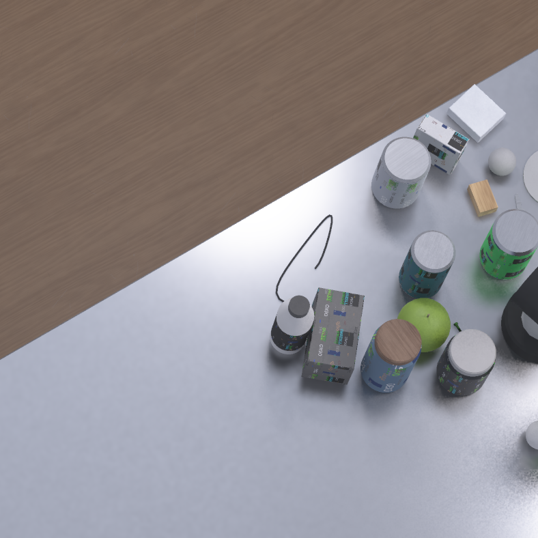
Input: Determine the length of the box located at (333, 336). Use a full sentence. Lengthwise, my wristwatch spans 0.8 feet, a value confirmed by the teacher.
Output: The span of the box located at (333, 336) along its longest direction is 0.4 feet.
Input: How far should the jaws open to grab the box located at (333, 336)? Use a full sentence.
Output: The span of the box located at (333, 336) from edge to edge is 0.2 feet.
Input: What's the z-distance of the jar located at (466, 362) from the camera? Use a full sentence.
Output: The camera is separated from the jar located at (466, 362) by 12.7 feet.
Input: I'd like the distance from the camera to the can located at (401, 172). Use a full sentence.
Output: Along the camera's viewing axis, the can located at (401, 172) is 13 feet out.
